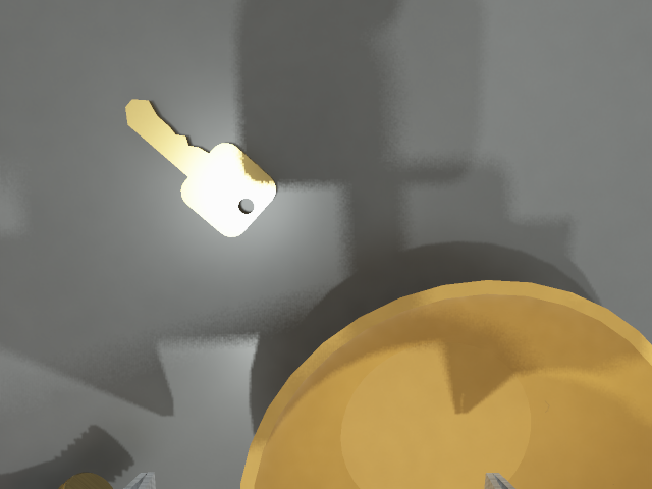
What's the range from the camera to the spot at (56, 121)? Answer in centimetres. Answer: 11.6 centimeters
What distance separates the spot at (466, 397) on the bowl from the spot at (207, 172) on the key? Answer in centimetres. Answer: 9.5 centimeters
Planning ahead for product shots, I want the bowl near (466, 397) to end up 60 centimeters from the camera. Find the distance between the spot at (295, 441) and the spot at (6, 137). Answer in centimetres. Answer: 10.5 centimeters
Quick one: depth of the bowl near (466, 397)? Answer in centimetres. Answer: 13.3 centimeters
